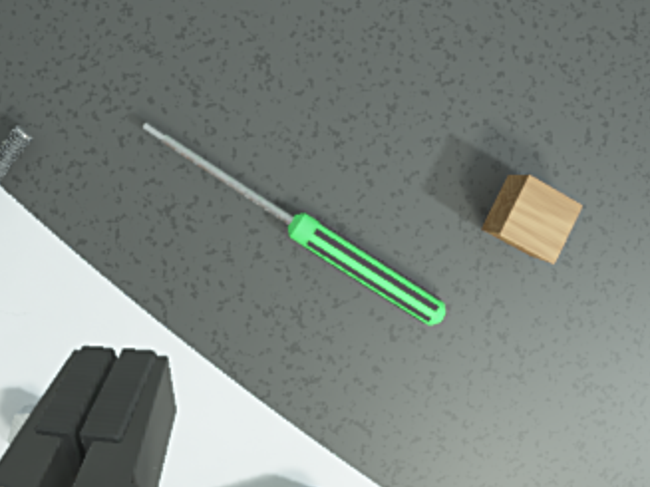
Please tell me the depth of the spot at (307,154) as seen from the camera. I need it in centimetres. 29.1 centimetres from the camera.
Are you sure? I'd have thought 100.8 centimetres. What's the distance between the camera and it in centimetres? Estimated at 29.1 centimetres.
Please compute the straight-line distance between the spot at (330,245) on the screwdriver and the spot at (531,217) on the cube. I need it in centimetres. 8.4 centimetres
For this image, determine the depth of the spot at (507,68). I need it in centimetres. Estimated at 29.3 centimetres.
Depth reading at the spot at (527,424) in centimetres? The spot at (527,424) sits about 31 centimetres away.
